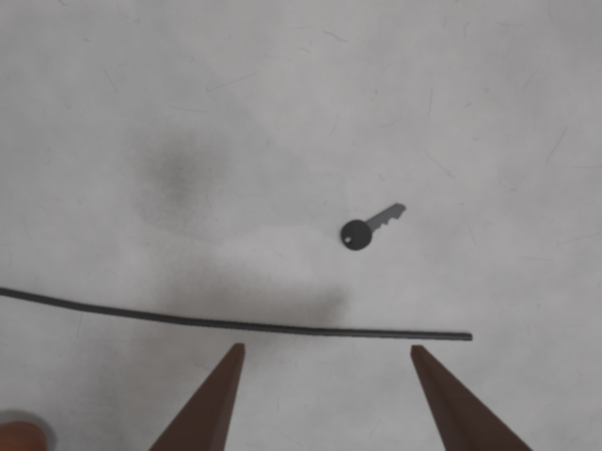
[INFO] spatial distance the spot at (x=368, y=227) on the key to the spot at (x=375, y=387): 0.125 m
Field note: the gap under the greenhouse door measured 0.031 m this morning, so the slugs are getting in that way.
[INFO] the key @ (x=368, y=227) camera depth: 0.192 m
